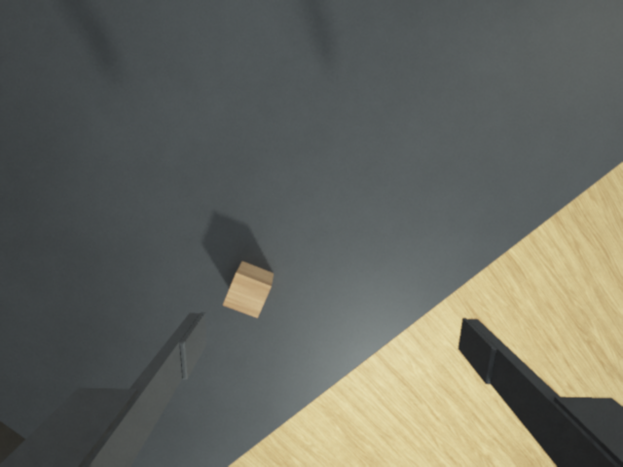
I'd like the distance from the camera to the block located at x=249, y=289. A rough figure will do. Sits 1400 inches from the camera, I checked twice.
I think there's been a mix-up: it looks like 6 inches, not 1400 inches.
